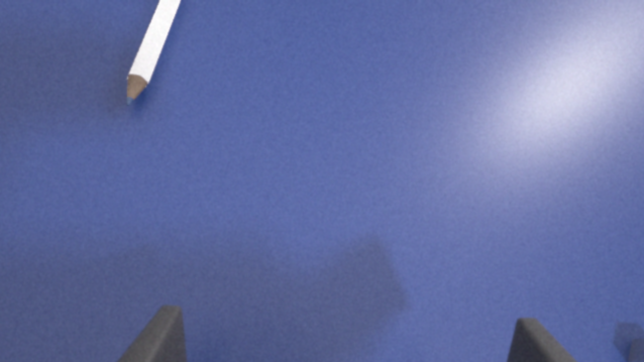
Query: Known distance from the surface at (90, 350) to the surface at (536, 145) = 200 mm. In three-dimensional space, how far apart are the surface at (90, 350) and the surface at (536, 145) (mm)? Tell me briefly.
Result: It's 200 mm, as stated.
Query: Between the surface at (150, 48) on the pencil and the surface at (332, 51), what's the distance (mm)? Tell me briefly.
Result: 85 mm
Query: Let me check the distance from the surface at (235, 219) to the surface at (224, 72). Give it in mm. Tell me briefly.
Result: It comes to 73 mm.
